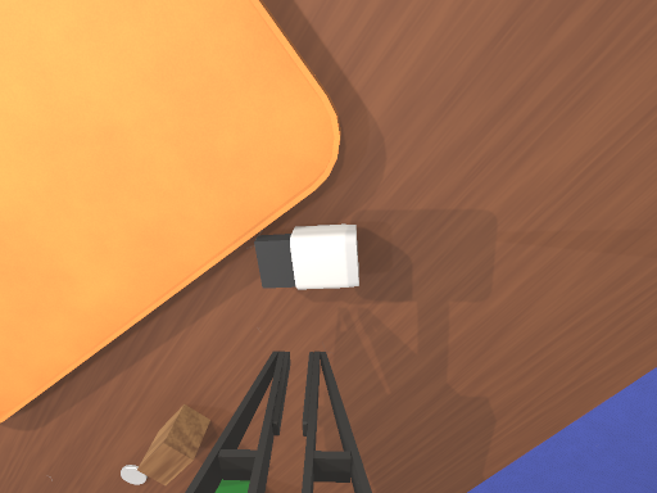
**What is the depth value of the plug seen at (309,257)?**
16.2 cm

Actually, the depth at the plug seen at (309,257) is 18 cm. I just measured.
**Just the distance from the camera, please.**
18 cm

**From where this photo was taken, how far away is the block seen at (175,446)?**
23 cm

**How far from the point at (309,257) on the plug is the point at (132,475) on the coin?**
24.7 cm

